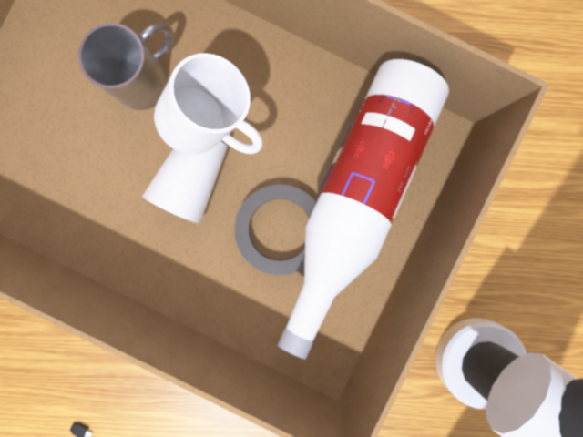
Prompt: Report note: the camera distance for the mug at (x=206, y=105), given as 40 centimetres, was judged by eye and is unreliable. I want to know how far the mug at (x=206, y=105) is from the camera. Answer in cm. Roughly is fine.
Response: about 55 centimetres

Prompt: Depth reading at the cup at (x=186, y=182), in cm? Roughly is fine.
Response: about 55 centimetres

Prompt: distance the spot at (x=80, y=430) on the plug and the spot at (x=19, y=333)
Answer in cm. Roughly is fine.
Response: about 14 centimetres

